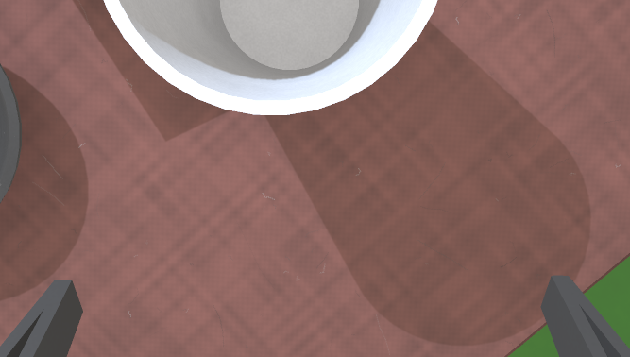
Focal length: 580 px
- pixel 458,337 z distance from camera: 207 mm.
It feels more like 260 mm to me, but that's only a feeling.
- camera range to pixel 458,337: 207 mm.
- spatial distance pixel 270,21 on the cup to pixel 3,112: 93 mm.
